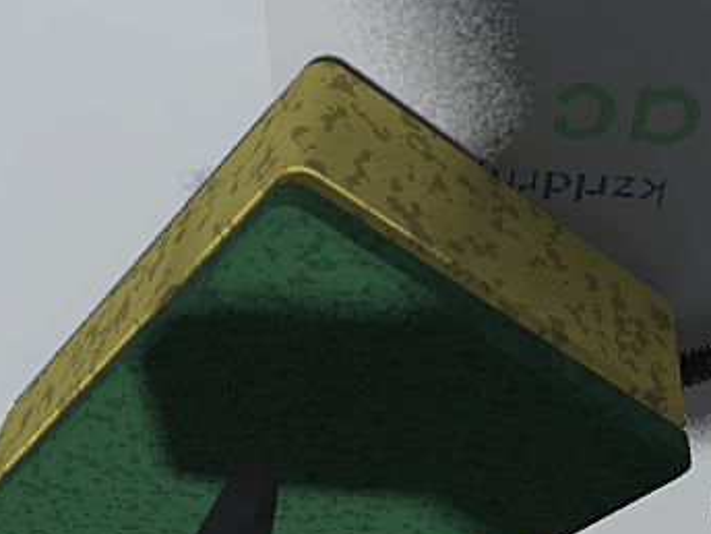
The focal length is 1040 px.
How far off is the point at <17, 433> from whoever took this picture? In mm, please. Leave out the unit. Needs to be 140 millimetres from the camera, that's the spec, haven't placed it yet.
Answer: 172
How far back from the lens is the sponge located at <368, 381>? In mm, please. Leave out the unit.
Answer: 129
